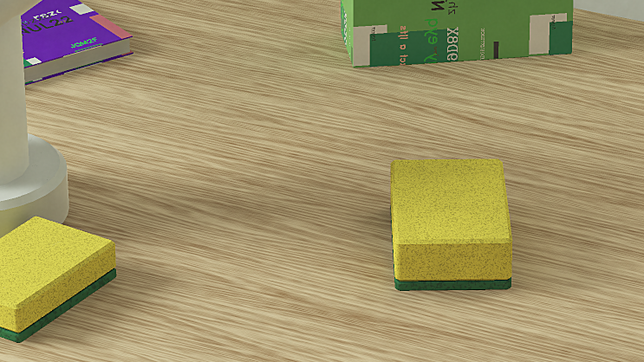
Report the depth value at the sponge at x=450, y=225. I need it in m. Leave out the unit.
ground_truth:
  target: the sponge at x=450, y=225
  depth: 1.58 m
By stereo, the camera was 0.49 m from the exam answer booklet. 1.58
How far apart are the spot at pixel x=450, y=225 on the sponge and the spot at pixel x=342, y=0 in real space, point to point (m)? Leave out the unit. 0.28
